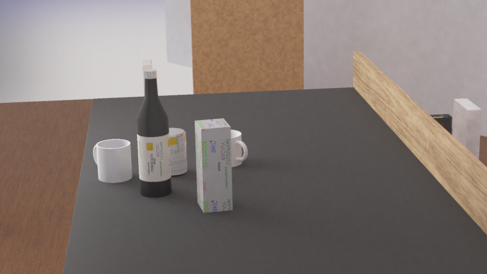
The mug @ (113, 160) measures 0.1 m across.
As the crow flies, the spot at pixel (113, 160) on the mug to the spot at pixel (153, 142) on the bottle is 0.2 m.
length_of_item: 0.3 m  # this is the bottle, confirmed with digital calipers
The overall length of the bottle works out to 0.3 m.
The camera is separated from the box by 2.2 m.
